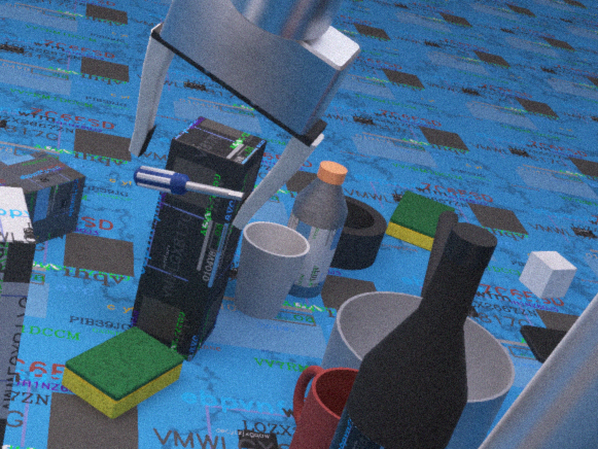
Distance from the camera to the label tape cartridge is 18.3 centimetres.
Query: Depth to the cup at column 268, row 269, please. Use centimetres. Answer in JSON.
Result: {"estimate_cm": 102.1}
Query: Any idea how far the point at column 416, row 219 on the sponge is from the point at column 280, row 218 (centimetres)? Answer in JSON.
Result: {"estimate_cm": 18.5}
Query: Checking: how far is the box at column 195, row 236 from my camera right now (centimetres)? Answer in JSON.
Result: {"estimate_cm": 90}
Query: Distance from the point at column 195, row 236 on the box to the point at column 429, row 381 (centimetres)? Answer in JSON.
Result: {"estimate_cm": 32}
